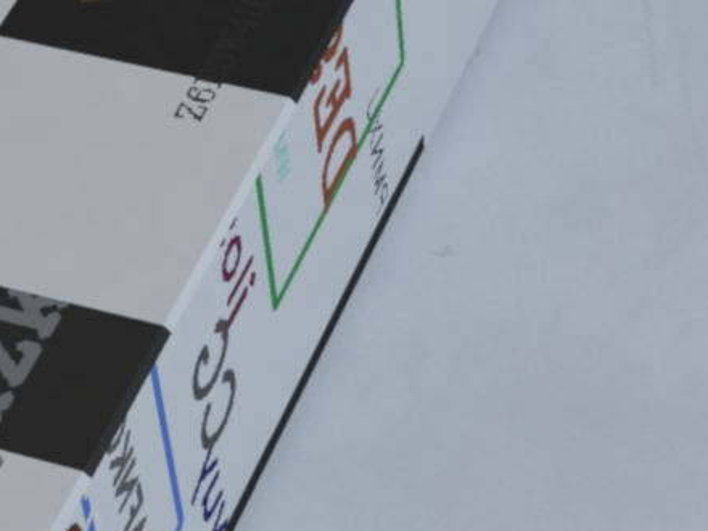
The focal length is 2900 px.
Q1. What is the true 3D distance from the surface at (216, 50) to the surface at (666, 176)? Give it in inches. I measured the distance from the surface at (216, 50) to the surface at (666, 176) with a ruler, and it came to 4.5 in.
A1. 4.5 in

